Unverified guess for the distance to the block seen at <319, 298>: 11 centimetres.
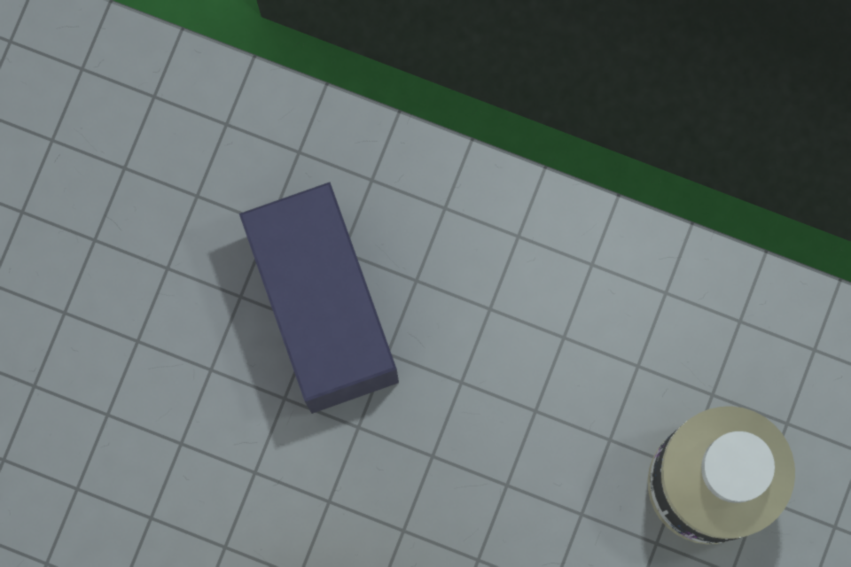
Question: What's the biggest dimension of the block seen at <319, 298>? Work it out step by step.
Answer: Distance from the camera ≈ 113.2 cm
Edge pixels: (284, 197), (355, 398)
Size in the image = √((355 - 284)² + (398 - 197)²) = 213 px
Focal length ≈ 2440 px
Physical size = distance from the camera · size in the image / focal length = 113.2 · 213 / 2440 = 9.9 cm
